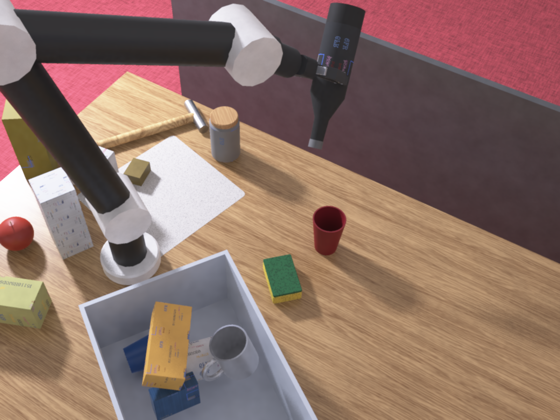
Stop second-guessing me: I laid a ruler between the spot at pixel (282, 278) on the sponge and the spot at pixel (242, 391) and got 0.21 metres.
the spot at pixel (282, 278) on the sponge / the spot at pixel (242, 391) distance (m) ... 0.21
